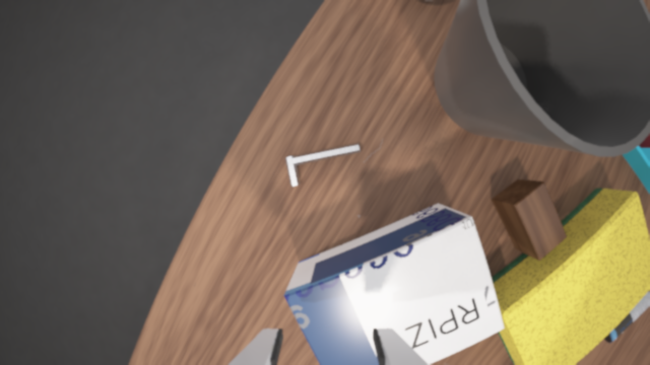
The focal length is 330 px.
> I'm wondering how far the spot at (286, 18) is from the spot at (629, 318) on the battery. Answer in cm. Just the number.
110.3
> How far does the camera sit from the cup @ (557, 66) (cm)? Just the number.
12.9
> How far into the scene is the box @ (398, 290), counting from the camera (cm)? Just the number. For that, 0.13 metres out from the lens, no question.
13
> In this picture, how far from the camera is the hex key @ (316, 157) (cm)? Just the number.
17.6
